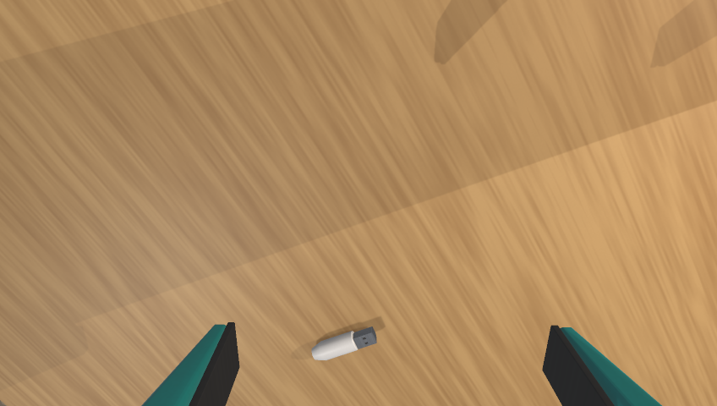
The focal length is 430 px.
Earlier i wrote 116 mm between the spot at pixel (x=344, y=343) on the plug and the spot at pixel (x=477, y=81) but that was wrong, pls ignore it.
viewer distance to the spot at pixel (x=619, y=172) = 221 mm
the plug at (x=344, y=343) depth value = 247 mm
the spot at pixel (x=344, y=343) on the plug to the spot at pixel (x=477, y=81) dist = 160 mm
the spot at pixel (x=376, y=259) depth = 240 mm
